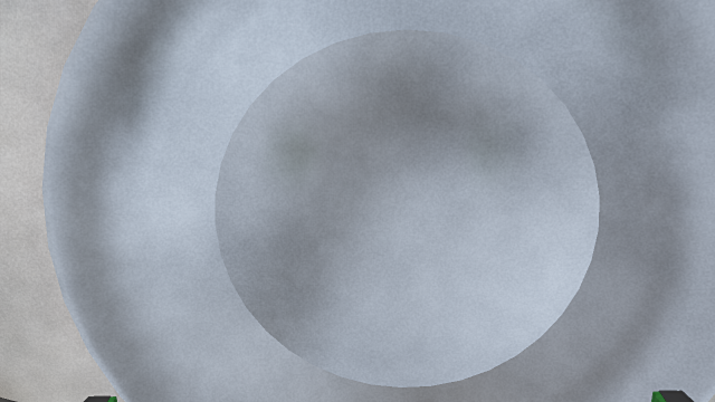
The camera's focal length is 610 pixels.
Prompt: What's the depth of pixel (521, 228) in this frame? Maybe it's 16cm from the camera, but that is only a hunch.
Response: About 19.8cm.

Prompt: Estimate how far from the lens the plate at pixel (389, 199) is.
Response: About 19.7cm.

